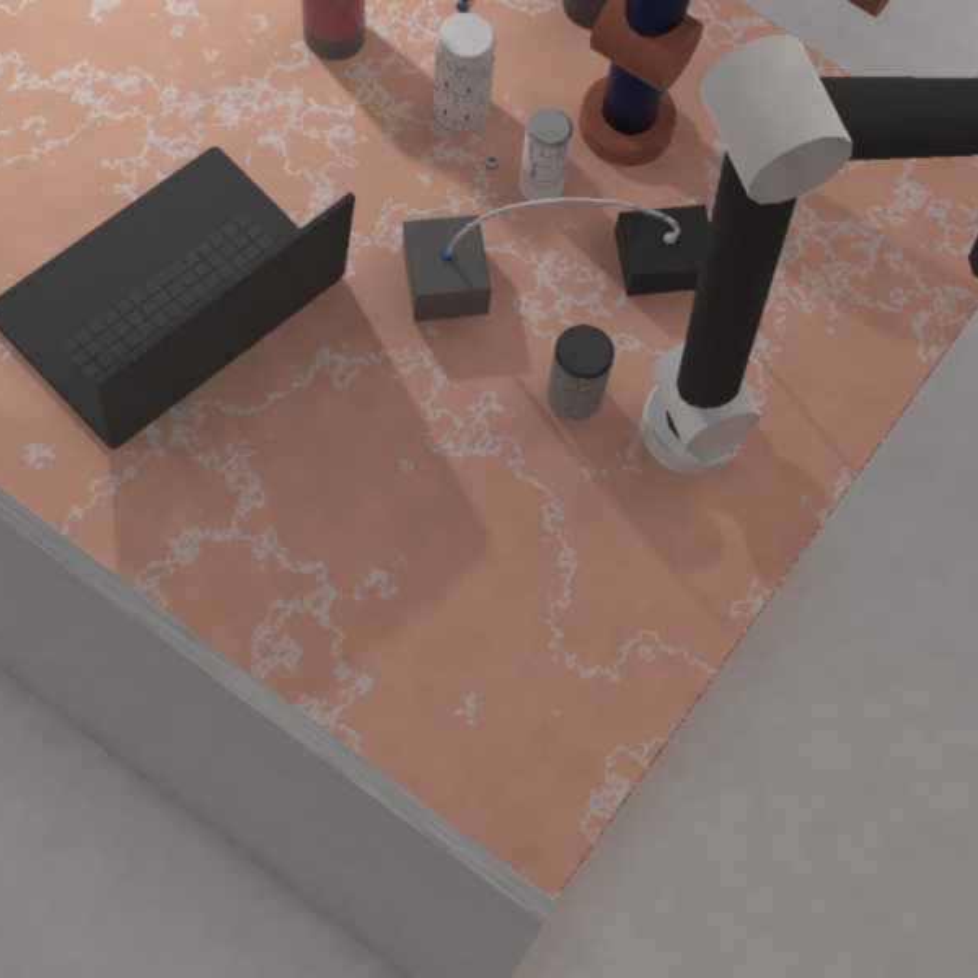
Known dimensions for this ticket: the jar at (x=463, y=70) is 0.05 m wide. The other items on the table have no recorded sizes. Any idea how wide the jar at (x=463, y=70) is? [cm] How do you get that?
True size ≈ 5.0 cm (as stated)
There's nothing to calculate: the width is 5.0 cm.
